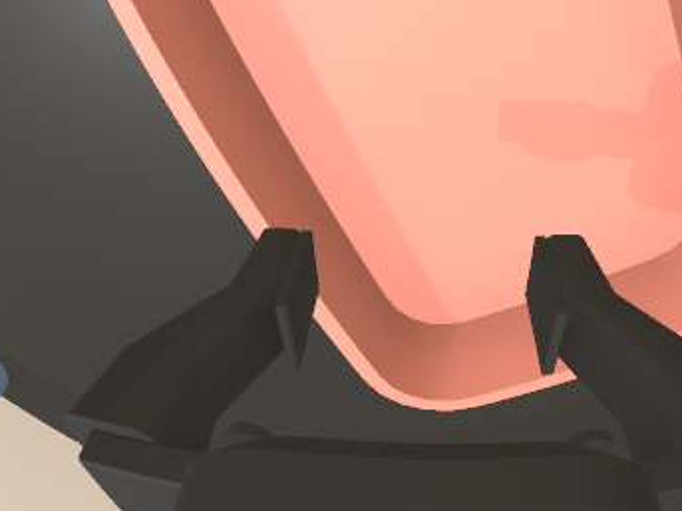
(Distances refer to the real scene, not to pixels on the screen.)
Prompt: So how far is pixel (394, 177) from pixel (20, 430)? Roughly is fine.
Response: 48 centimeters.

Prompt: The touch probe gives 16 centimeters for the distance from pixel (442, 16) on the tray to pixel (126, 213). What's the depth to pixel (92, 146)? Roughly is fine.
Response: 21 centimeters.

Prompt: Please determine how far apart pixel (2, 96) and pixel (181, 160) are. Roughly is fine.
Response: 10 centimeters.

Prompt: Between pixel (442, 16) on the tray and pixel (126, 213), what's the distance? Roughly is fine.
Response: 16 centimeters.

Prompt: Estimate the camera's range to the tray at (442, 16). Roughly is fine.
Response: 15 centimeters.

